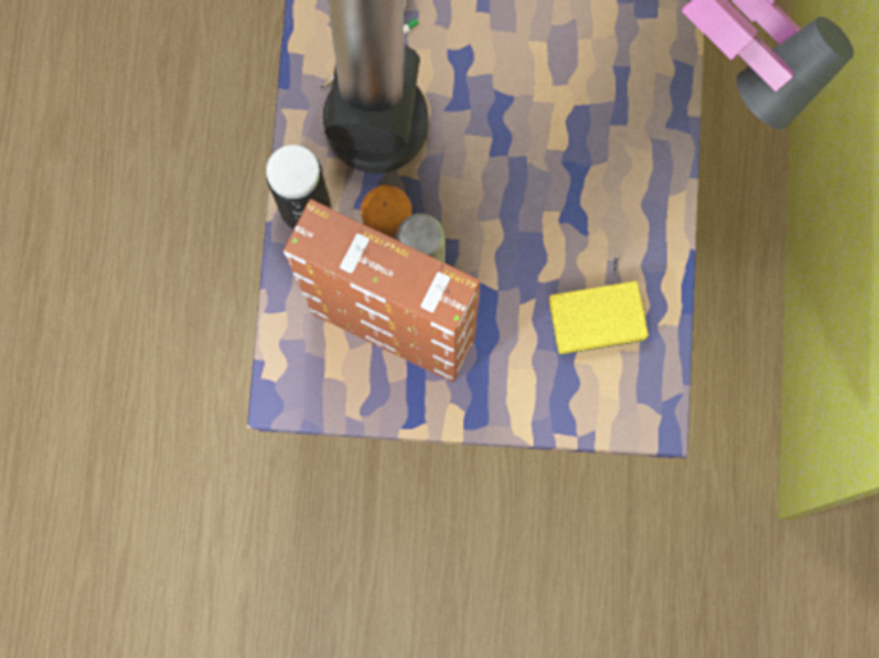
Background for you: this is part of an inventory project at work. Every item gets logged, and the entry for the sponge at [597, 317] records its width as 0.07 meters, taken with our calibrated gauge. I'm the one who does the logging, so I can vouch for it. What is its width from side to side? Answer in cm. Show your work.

Actual span = 7.0 cm (as stated)
There's nothing to calculate: the width is 7.0 cm.
